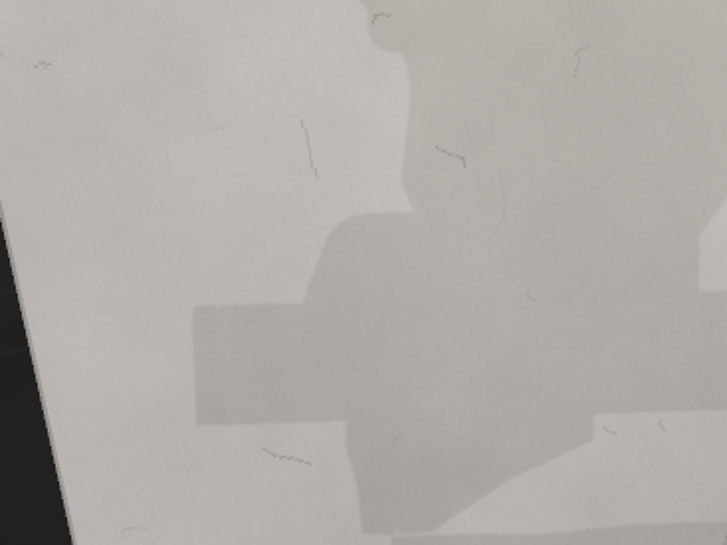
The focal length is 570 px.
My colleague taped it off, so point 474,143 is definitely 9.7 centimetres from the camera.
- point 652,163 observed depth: 9.9 centimetres
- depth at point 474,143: 9.7 centimetres
